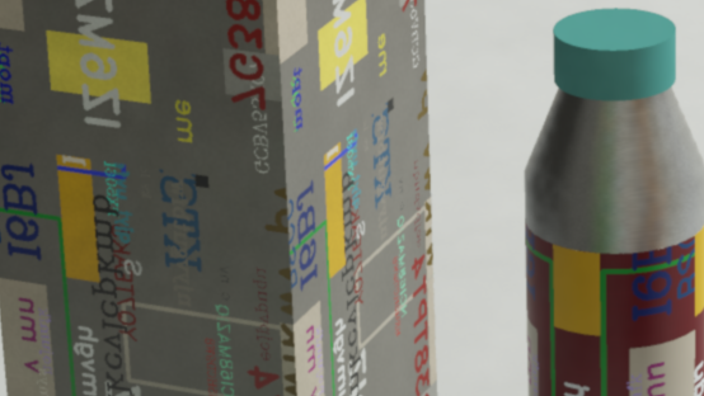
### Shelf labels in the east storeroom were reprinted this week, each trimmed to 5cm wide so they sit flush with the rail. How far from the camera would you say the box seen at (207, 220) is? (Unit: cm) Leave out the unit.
68

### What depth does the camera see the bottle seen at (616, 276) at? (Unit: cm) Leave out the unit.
81

